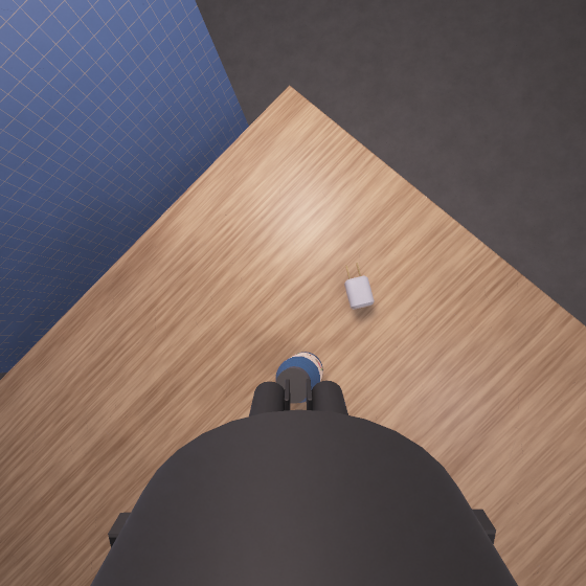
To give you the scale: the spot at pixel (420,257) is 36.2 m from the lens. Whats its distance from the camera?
About 36.2 cm, going by the photo. Is 36.2 m a typo?
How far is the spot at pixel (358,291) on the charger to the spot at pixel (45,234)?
59.1 cm
